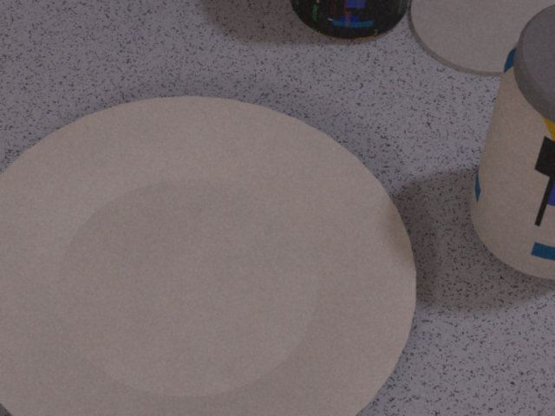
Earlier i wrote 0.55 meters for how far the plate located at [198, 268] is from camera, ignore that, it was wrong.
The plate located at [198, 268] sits 0.74 meters from the camera.
